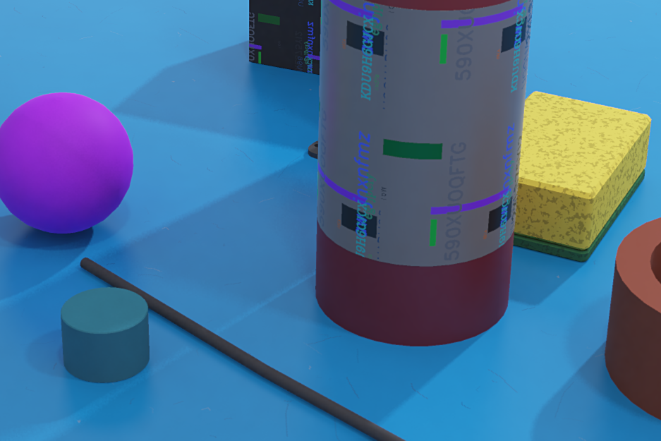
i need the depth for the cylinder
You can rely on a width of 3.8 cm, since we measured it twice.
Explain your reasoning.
Physical span = 3.8 cm (given)
Endpoints: (62, 336), (148, 333)
Span in the image = √((148 − 62)² + (336 − 333)²) = 86 px
Focal length ≈ 1620 px
Depth = focal length × physical span / span in the image = 1620 × 3.8 / 86 = 71.6 cm
